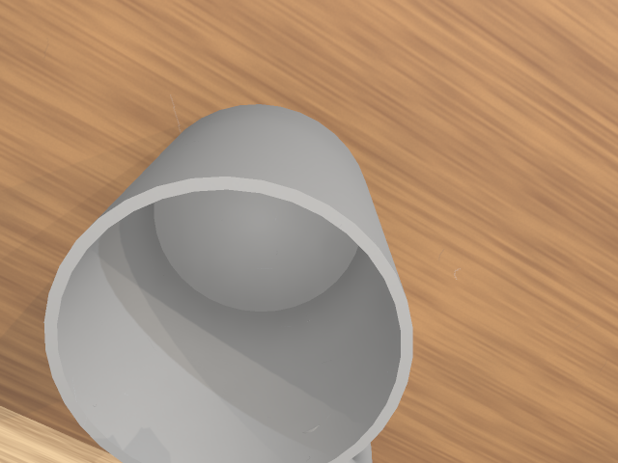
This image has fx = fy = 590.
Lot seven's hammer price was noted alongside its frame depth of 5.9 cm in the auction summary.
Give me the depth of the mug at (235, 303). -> approx. 24.9 cm
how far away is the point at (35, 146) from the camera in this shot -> approx. 22.9 cm
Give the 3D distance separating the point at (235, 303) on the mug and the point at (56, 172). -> approx. 8.7 cm
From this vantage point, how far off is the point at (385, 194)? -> approx. 23.7 cm
